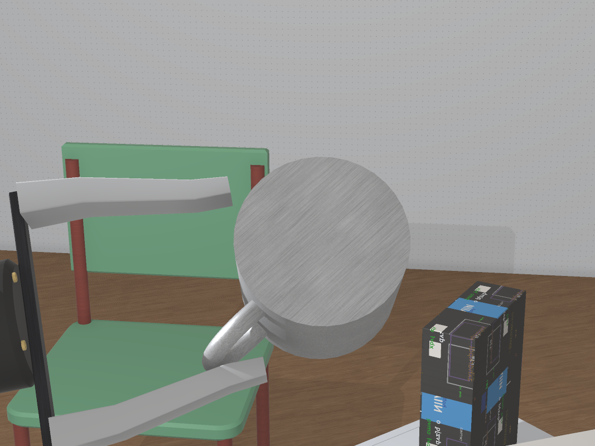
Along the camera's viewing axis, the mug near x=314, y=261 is 21.3 inches out.
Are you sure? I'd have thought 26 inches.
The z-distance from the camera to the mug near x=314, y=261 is 21.3 inches.
